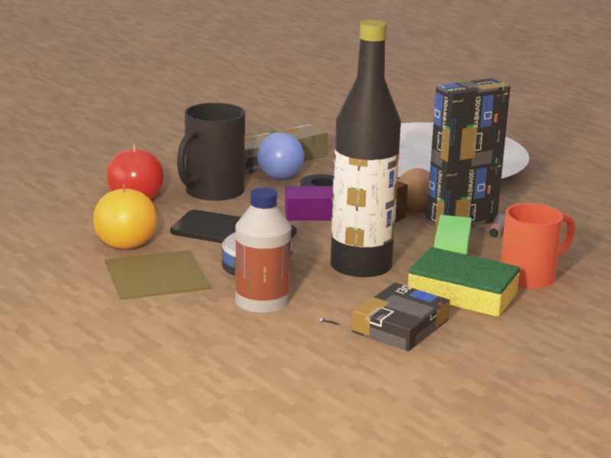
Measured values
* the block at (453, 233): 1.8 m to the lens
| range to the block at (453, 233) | 1.8 m |
